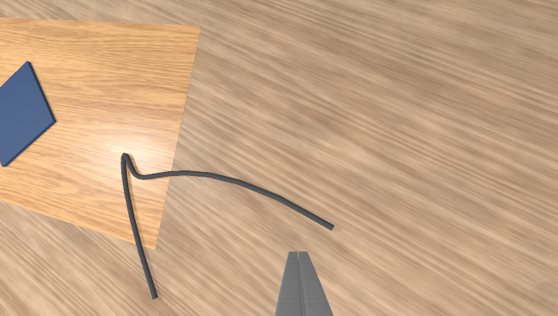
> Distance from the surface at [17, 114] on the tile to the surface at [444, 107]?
The Euclidean distance from the surface at [17, 114] on the tile to the surface at [444, 107] measures 54.2 centimeters.
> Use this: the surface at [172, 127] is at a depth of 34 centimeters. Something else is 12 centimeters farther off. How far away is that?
Going by the figure you gave, it's 46 centimeters.
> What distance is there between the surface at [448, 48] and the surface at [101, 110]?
Taking depth into account, the surface at [448, 48] and the surface at [101, 110] are 40.1 centimeters apart.
